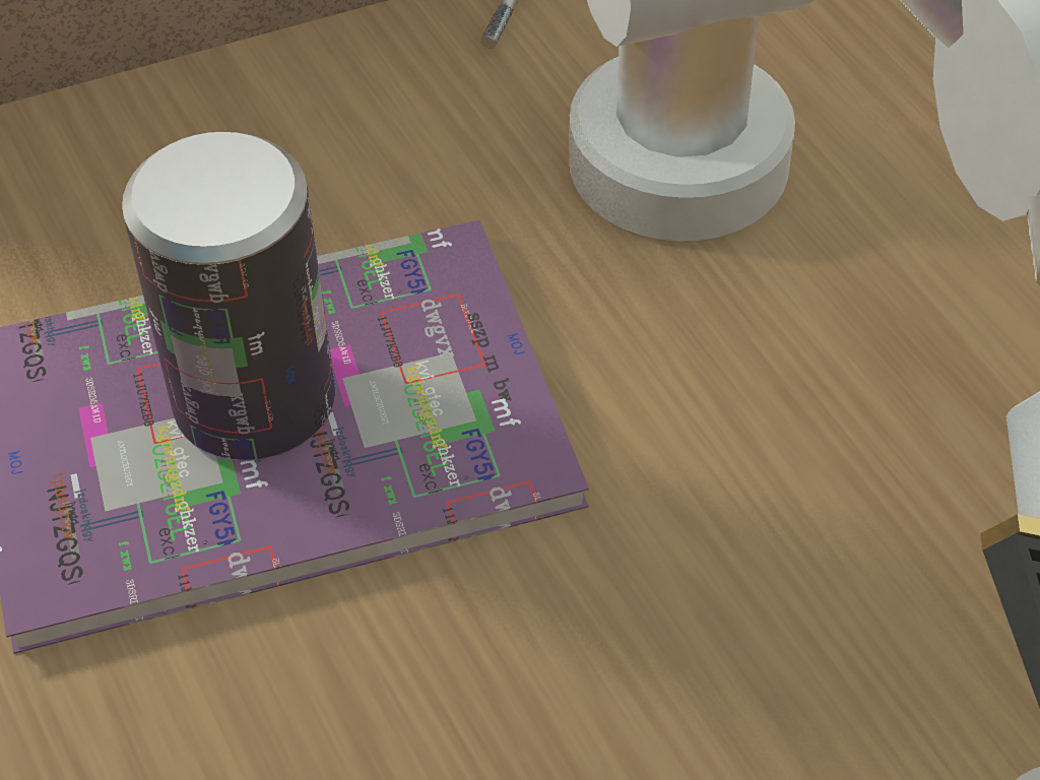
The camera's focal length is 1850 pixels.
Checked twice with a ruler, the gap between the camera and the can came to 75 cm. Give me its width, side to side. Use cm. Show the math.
Distance from the camera ≈ 75.0 cm (given)
Edge pixels: (148, 317), (319, 275)
Size in the image = √((319 − 148)² + (317 − 275)²) = 176 px
Actual size = distance from the camera × size in the image / focal length = 75.0 × 176 / 1850 = 7.1 cm
